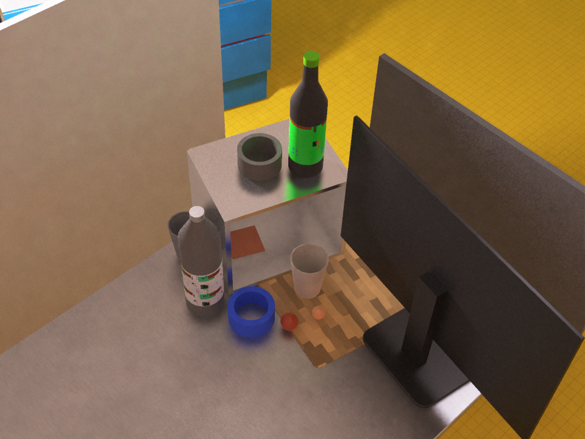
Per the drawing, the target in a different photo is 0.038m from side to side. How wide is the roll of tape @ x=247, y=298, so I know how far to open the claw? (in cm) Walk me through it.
Distance from the camera: about 185.0 cm
Endpoints: (228, 311), (274, 311)
Size in pixels = 274 - 228 = 46 px
Focal length: about 850 px
Physical size = distance from the camera * size in pixels / focal length = 185.0 * 46 / 850 = 10.0 cm
